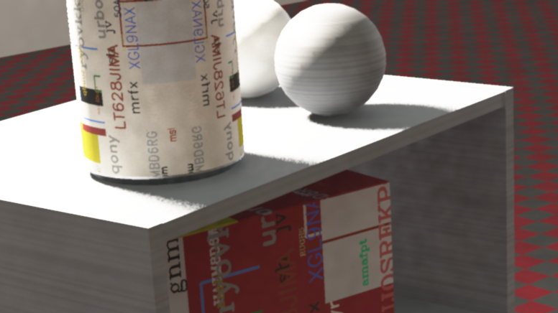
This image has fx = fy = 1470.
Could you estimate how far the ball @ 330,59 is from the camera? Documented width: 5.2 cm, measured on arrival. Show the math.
Real size ≈ 5.2 cm (your figure)
Endpoints: (291, 98), (369, 20)
Size in the image = √((369 − 291)² + (98 − 20)²) = 110 px
Depth = focal length × real size / size in the image = 1470 × 5.2 / 110 = 69.5 cm
